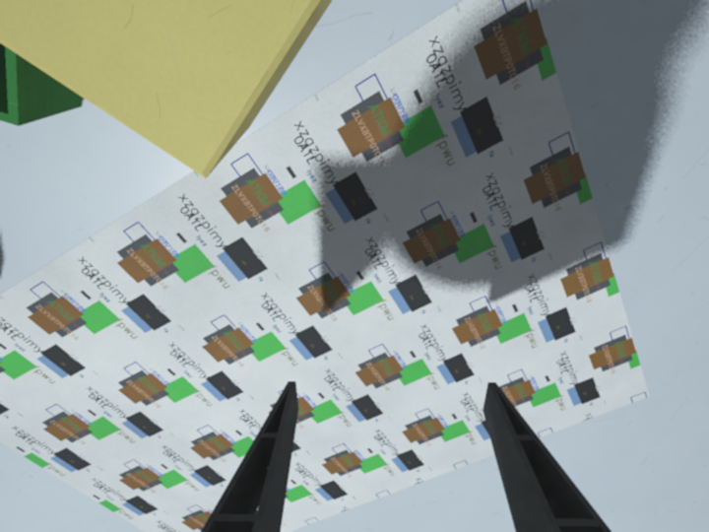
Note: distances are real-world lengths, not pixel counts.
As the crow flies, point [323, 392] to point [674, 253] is 6.5 inches.
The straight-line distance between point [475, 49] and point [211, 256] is 4.7 inches.
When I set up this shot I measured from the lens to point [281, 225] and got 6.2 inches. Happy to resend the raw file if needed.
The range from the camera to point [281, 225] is 6.2 inches.
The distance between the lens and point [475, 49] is 5.1 inches.
